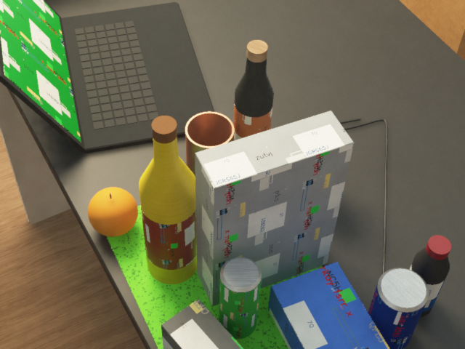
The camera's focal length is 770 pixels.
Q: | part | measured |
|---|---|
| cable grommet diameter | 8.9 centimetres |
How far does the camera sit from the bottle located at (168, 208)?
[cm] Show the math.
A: Real size ≈ 7.0 cm
Endpoints: (140, 200), (195, 199)
Apparent size = √((195 − 140)² + (200 − 199)²) = 55 px
Distance = focal length × real size / apparent size = 770 × 7.0 / 55 = 98.0 cm
